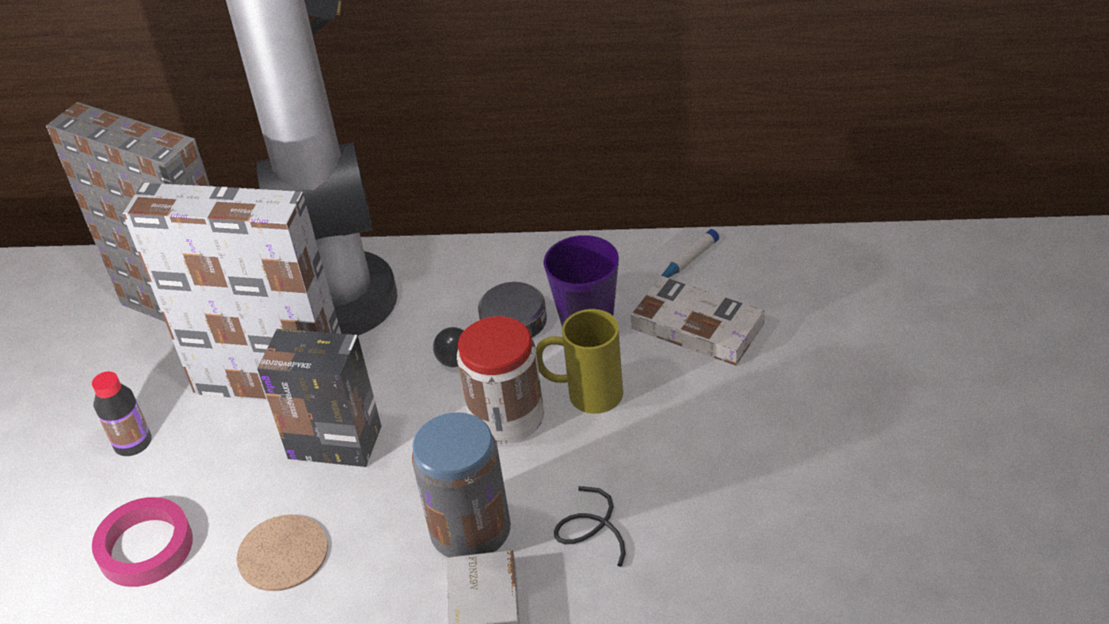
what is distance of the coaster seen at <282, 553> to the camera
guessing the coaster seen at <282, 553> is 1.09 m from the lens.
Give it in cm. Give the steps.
True size ≈ 9.9 cm
Endpoints: (239, 568), (325, 536)
Size in the image = √((325 - 239)² + (568 - 536)²) = 92 px
Focal length ≈ 1360 px
Distance from the camera = focal length × true size / size in the image = 1360 × 9.9 / 92 = 146.3 cm
